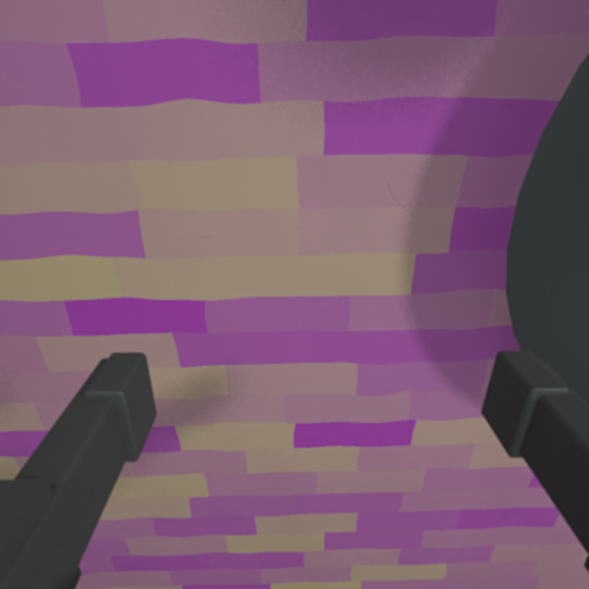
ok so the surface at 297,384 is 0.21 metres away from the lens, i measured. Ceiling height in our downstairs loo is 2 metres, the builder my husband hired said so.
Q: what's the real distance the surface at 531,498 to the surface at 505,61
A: 0.257 metres
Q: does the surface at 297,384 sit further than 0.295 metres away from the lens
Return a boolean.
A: False
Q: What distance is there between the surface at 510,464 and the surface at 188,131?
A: 0.256 metres
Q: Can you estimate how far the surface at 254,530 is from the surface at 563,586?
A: 0.248 metres
